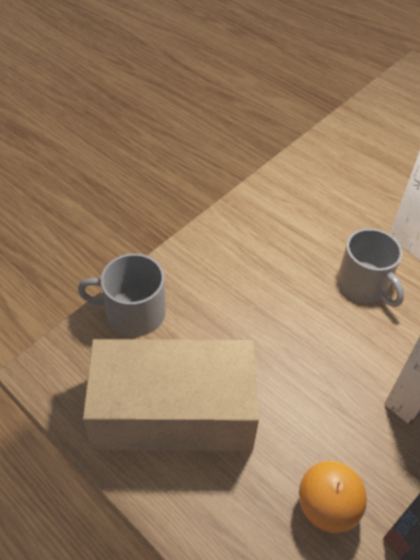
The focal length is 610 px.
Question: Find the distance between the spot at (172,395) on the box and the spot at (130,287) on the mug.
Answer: 23.7 centimeters

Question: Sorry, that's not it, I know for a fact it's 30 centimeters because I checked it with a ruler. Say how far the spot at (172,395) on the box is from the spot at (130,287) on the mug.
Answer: 30 centimeters

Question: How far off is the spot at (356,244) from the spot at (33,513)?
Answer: 121.5 centimeters

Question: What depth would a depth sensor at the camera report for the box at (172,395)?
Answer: 90.3 centimeters

